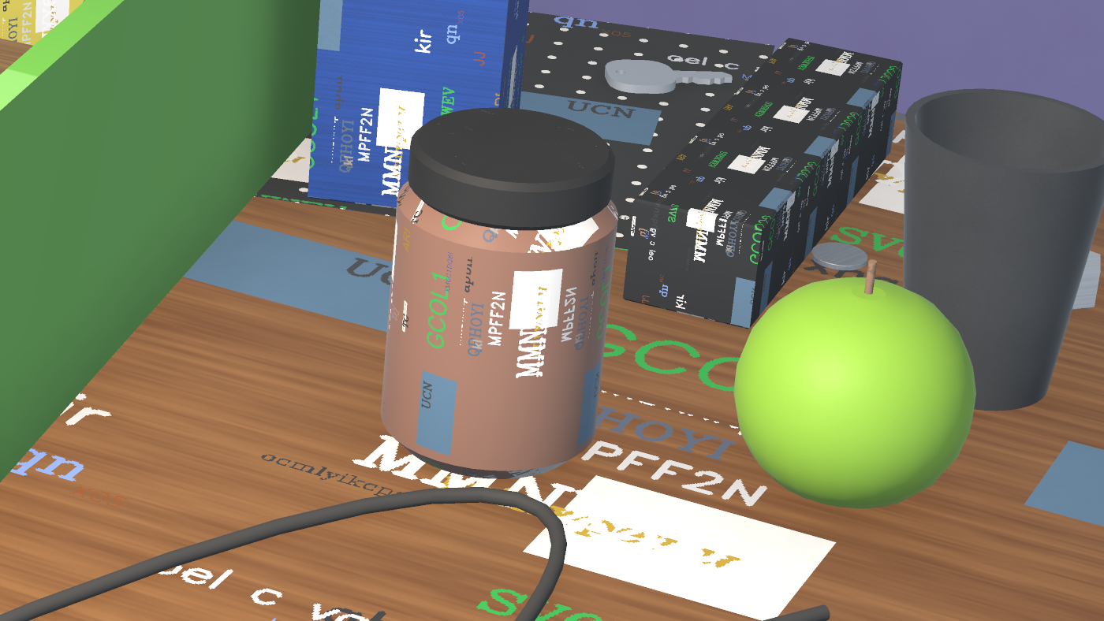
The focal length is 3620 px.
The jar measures 2.6 in across.
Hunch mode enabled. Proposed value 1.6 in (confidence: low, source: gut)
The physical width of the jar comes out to 2.6 in.
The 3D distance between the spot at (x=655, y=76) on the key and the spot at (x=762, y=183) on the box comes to 7.1 in.
